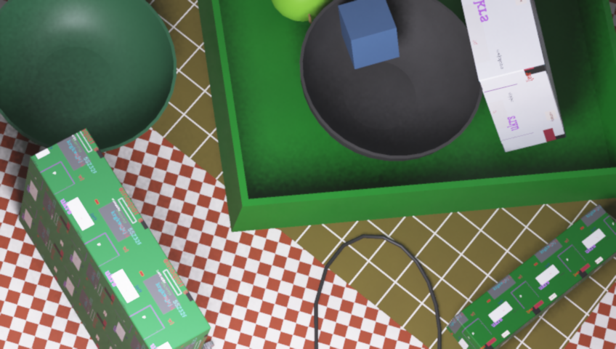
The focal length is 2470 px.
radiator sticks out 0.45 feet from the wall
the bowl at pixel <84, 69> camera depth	8 feet.
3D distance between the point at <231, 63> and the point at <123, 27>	0.4 feet.
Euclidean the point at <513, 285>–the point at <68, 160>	1.5 feet.
